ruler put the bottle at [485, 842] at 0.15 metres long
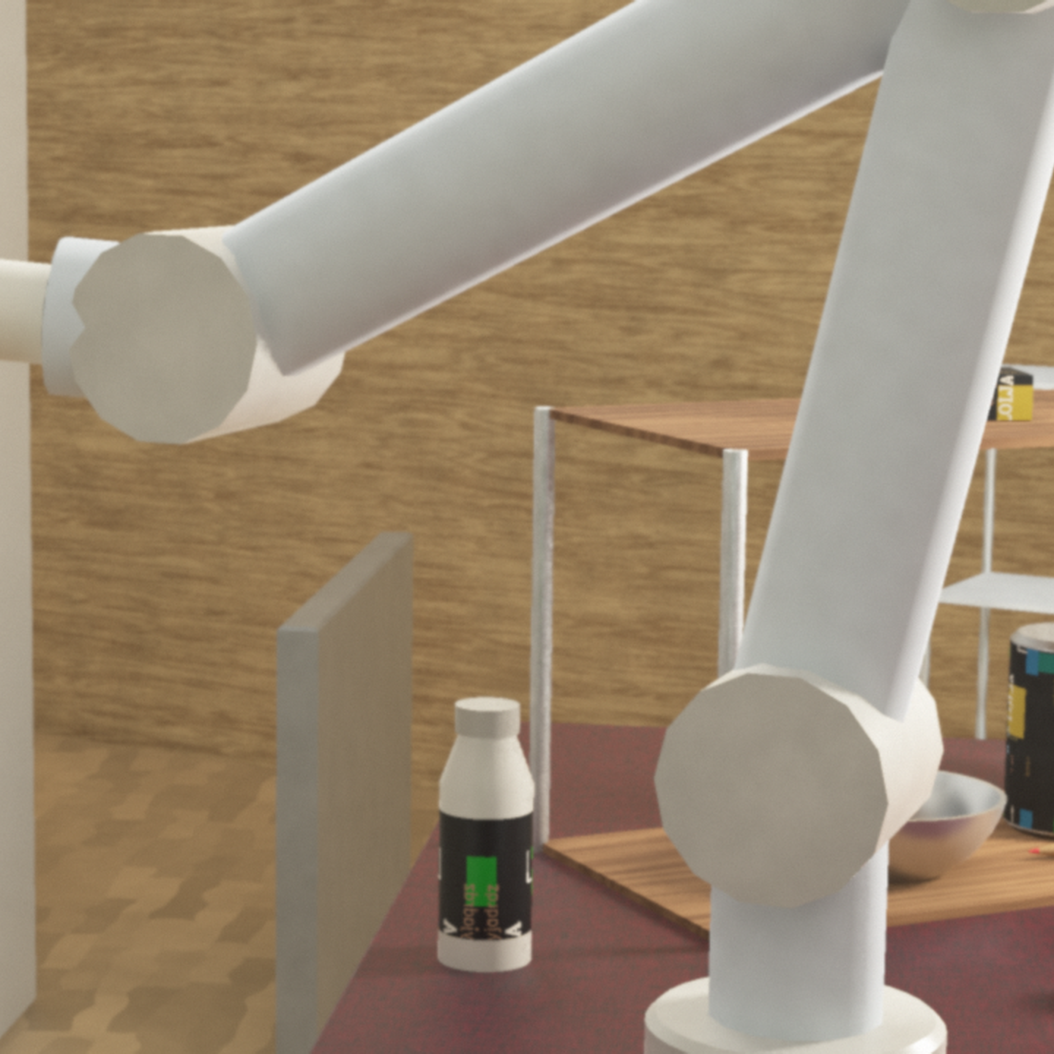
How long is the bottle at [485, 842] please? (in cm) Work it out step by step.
Actual size = 15.0 cm (from the question)
There's nothing to calculate: the length is 15.0 cm.
